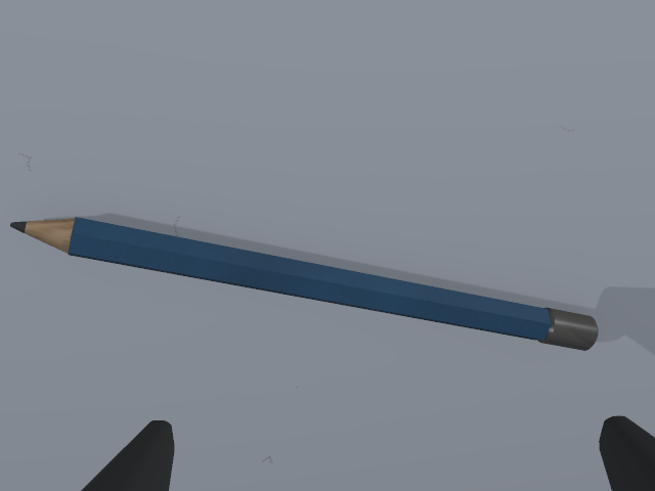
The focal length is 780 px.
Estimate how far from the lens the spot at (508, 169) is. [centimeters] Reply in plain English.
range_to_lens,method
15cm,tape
According to the information above, 15cm.
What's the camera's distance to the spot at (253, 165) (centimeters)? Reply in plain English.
The camera is 14cm from the spot at (253, 165).
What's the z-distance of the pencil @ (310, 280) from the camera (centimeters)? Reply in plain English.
It's 14.4cm away.
